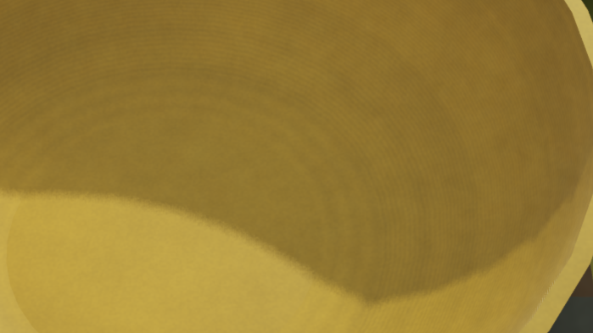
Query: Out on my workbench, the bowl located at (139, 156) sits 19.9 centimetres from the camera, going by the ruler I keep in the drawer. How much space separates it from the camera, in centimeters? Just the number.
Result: 19.9
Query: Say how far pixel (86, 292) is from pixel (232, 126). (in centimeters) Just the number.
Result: 4
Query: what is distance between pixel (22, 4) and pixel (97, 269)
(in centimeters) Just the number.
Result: 5.1
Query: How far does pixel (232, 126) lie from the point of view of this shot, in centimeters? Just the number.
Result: 20.3
